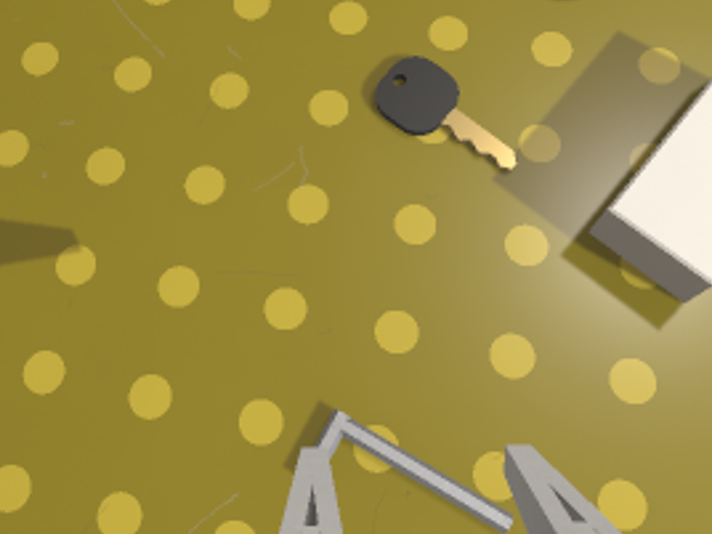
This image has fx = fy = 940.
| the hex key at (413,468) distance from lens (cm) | 25 |
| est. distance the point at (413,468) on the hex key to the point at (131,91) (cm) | 13 |
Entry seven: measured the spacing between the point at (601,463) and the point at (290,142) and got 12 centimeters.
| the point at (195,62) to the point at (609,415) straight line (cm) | 15 |
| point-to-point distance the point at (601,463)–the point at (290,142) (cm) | 12 |
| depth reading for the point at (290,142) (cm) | 28 |
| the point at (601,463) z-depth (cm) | 26 |
